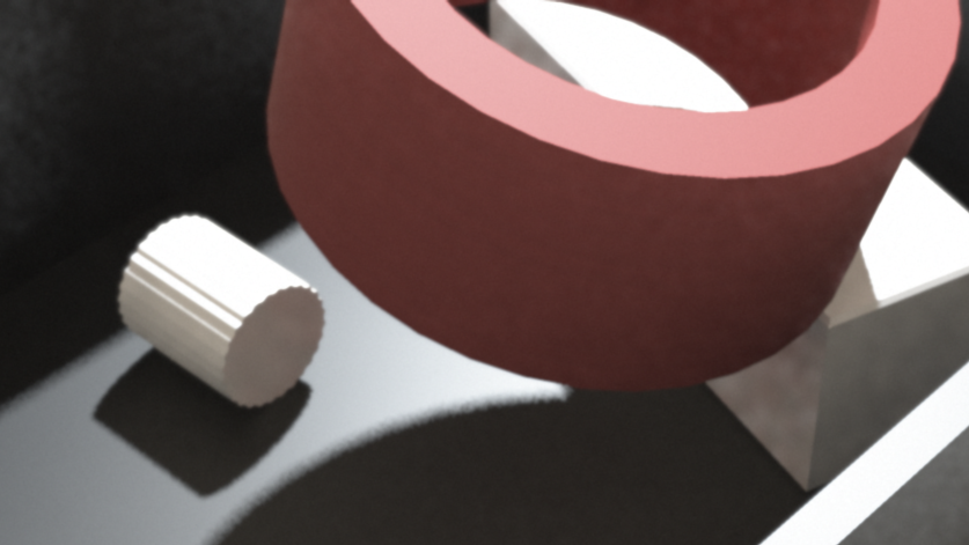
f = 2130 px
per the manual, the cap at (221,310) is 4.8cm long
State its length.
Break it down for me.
Real size = 4.8 cm (your figure)
There's nothing to calculate: the length is 4.8 cm.
